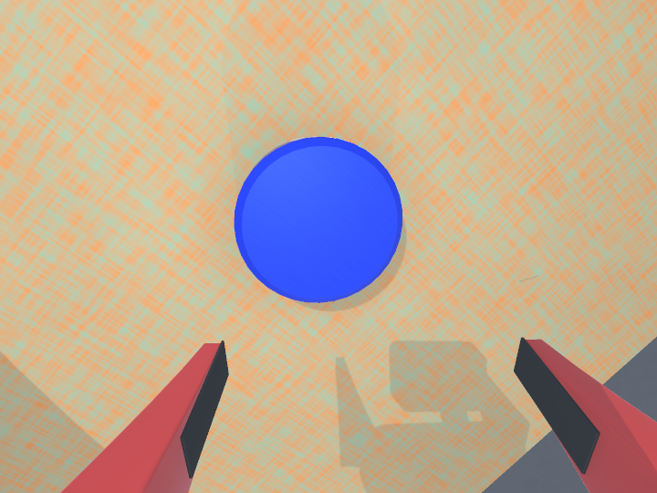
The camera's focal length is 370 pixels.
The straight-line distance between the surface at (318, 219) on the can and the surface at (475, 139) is 0.11 m.
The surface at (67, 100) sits 0.181 m from the camera.
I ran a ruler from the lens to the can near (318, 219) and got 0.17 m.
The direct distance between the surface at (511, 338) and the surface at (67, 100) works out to 0.284 m.
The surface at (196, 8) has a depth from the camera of 0.168 m.
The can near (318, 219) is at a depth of 0.17 m.
